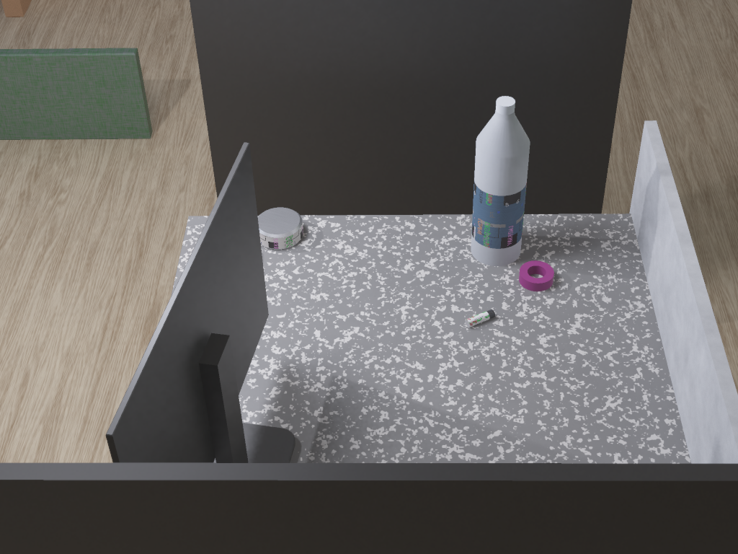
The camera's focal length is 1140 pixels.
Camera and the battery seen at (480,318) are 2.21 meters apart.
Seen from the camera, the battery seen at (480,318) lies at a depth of 2.21 meters.
